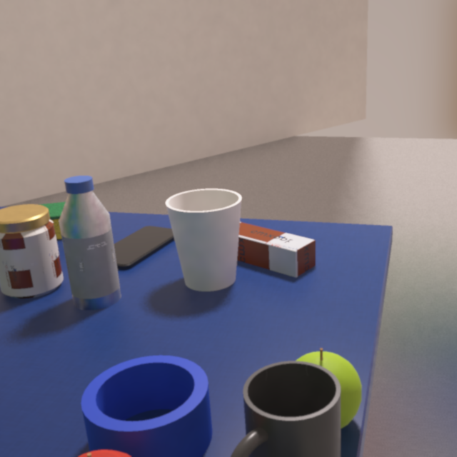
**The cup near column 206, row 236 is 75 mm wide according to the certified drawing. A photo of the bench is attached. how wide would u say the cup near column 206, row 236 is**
75 mm

